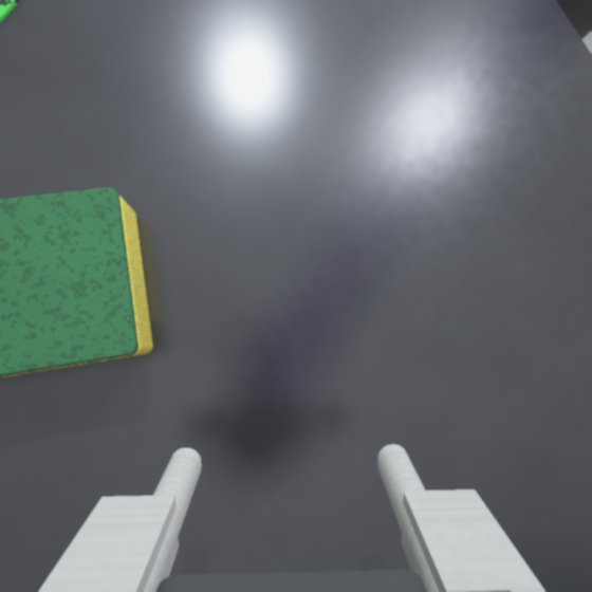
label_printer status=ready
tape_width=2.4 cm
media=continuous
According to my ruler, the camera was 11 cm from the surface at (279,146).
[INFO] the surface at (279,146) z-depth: 11 cm
